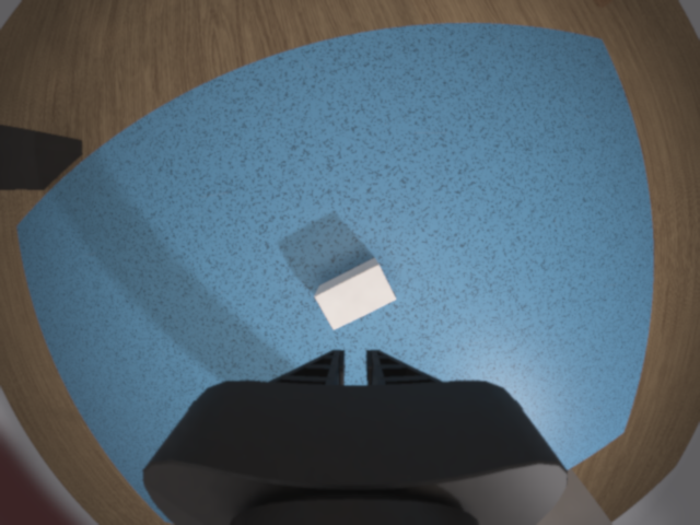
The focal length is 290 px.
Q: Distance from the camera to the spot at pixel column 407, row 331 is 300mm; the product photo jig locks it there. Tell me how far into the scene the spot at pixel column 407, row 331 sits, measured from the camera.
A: 300mm
